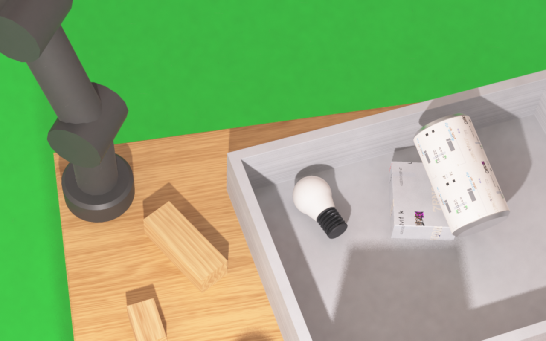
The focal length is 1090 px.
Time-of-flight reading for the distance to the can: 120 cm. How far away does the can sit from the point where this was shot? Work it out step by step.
Distance from the camera = 120.0 cm (your figure)
So the depth is 120.0 cm.
